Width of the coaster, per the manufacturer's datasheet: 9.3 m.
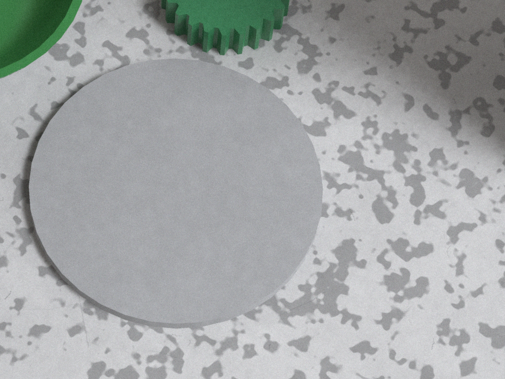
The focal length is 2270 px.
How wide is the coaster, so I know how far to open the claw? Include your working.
9.3 m can't be right, so I'll go by the picture.
Distance: about 72.2 cm
Opposite edges: (29, 180), (321, 206)
Size in pixels = sqrt((321 - 29)^2 + (206 - 180)^2) = 293 px
Real size = distance * size in pixels / focal length = 72.2 * 293 / 2270 = 9.3 cm
